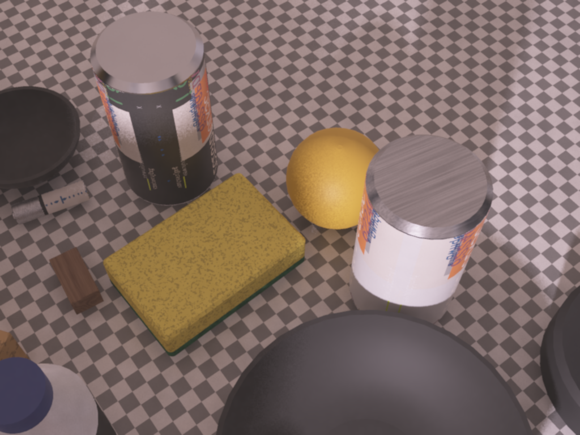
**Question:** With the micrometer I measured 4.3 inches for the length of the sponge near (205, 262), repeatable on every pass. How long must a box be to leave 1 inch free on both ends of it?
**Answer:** That comes to 6.3 inches.

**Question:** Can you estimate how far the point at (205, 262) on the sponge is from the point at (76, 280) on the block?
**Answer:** Straight line: 3.2 inches.

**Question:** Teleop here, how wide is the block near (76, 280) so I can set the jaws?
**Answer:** 0.7 inches wide.

